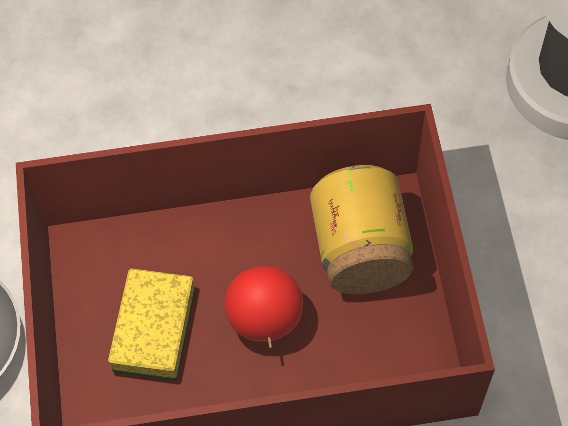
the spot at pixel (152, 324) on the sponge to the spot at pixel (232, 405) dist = 16.1 cm.
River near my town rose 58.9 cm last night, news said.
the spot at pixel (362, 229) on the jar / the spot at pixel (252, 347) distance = 15.4 cm.
